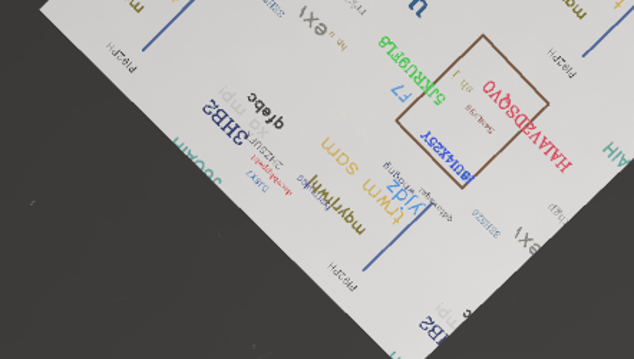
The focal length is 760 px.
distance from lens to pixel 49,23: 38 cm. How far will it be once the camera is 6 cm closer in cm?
32 cm
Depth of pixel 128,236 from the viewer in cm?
39 cm
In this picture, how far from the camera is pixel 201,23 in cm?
37 cm
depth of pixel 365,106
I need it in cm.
37 cm
